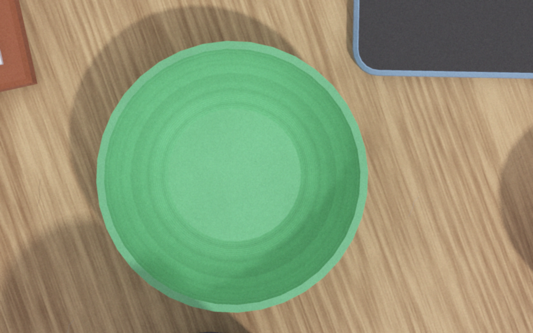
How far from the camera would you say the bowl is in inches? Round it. 19 inches
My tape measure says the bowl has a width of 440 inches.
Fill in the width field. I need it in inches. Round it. That 440 inches doesn't fit this picture. I'd estimate 4 inches.
